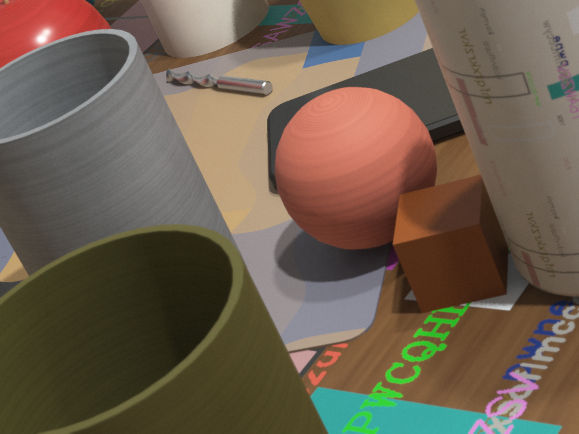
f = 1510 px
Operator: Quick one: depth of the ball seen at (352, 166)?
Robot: roughly 0.526 m
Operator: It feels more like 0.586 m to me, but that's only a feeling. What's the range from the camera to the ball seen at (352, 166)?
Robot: roughly 0.526 m
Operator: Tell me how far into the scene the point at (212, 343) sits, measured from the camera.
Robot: roughly 0.378 m
